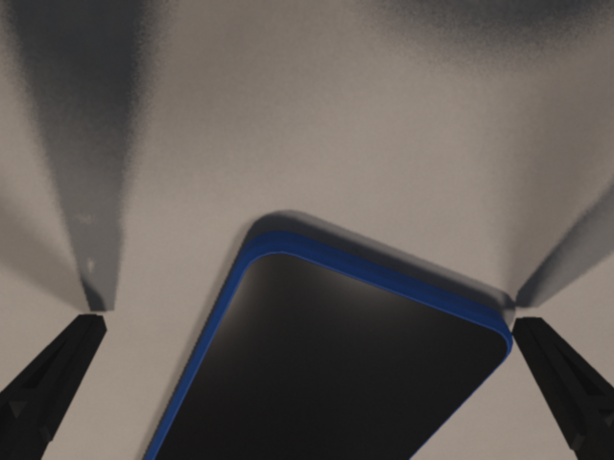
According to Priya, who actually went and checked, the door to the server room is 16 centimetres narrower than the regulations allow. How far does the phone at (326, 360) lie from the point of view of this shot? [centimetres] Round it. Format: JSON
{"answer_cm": 13}
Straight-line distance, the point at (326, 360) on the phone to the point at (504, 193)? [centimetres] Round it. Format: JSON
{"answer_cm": 6}
